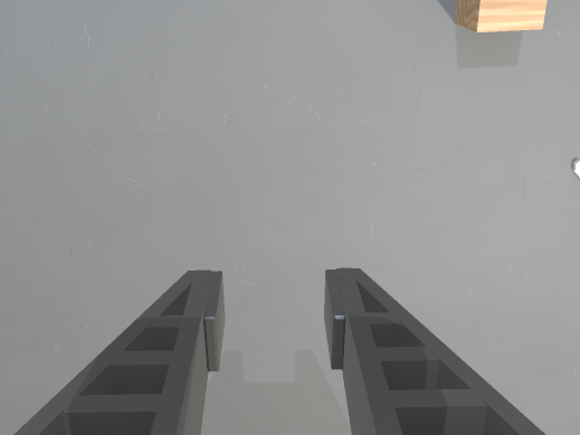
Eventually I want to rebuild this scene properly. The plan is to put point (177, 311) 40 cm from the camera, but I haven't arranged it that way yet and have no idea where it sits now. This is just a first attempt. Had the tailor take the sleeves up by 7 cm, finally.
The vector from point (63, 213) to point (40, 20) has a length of 9 cm.
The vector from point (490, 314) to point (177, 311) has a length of 24 cm.
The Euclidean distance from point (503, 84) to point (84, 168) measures 19 cm.
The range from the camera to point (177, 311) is 11 cm.
